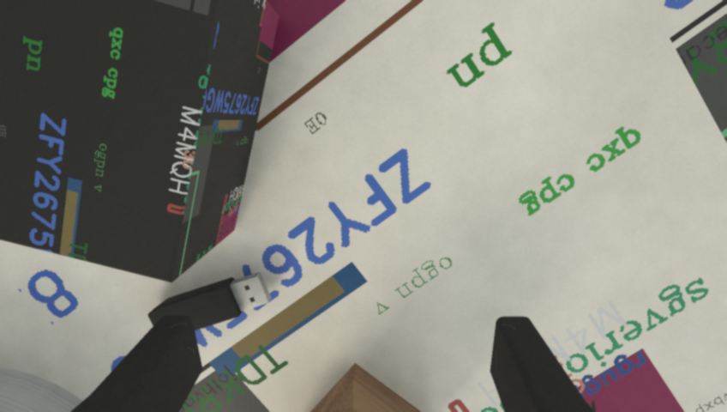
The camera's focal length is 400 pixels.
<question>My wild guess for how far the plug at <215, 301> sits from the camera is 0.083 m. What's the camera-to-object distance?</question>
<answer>0.154 m.</answer>
